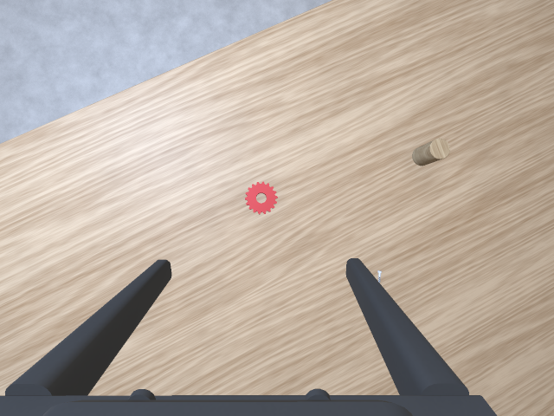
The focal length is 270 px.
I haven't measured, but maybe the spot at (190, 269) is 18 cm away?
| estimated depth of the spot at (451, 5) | 41.5 cm |
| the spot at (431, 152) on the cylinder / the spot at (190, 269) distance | 35.6 cm |
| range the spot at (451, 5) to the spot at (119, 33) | 110.7 cm |
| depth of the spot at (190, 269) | 36.7 cm |
